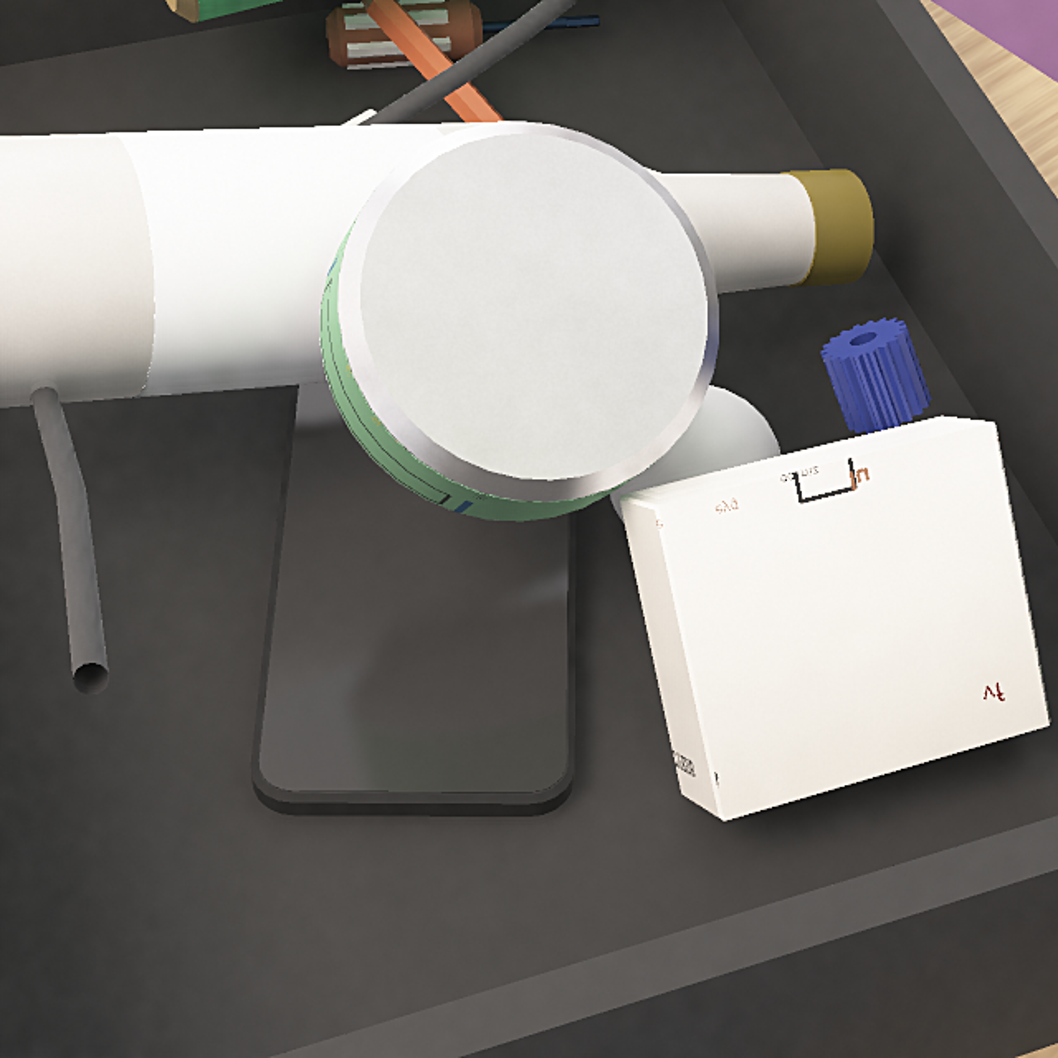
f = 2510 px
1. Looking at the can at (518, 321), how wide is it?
87 mm
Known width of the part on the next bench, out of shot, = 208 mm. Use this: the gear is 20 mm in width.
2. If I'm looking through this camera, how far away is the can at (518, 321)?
530 mm
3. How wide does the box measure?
84 mm
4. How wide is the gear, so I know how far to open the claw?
20 mm
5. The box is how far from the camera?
541 mm
